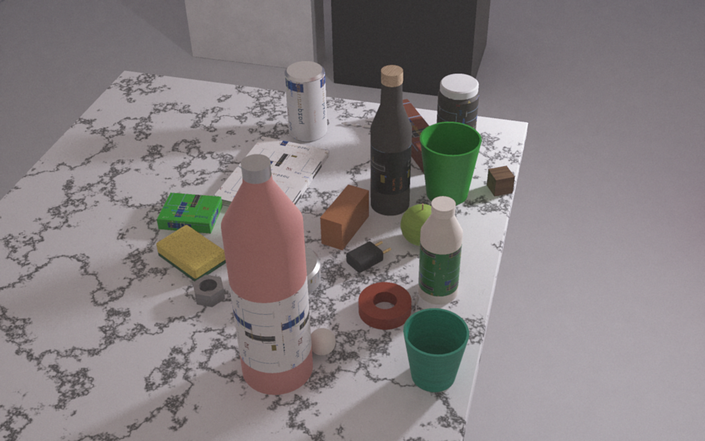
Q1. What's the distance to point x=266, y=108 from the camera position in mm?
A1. 1526 millimeters

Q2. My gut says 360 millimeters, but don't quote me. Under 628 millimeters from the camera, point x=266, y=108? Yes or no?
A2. No

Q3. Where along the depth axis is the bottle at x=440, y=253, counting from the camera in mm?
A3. 1080 millimeters

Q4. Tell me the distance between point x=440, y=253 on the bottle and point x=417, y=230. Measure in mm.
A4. 119 millimeters

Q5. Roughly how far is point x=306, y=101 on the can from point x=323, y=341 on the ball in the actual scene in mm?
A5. 483 millimeters

